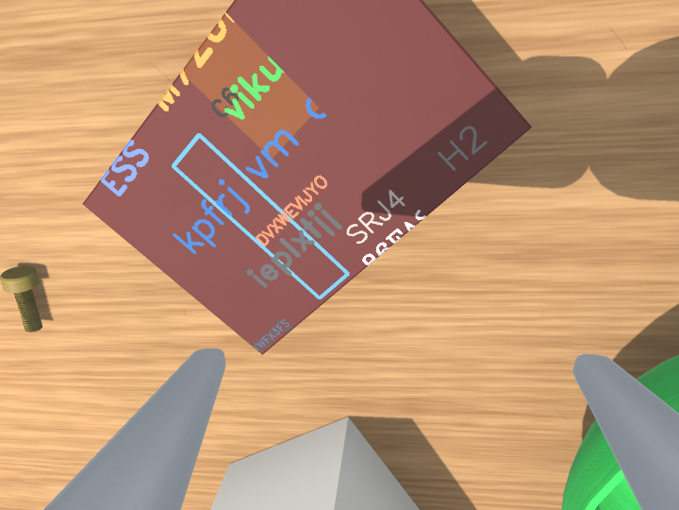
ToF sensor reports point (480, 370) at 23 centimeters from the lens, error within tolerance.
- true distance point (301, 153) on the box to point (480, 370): 13.5 centimeters.
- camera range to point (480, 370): 23 centimeters.
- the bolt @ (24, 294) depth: 23.2 centimeters.
